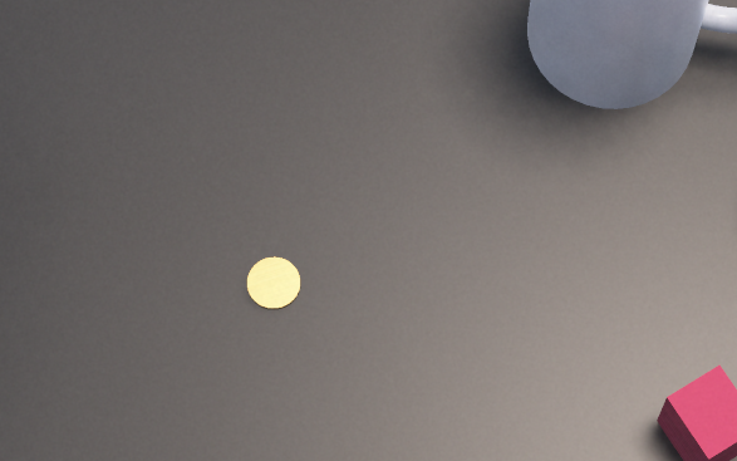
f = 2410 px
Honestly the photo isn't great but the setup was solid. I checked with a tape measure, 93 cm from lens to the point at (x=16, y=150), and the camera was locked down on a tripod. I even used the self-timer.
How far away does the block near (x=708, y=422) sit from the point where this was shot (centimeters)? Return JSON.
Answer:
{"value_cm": 85.8}
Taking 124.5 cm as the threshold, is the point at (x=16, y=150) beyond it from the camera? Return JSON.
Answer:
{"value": false}
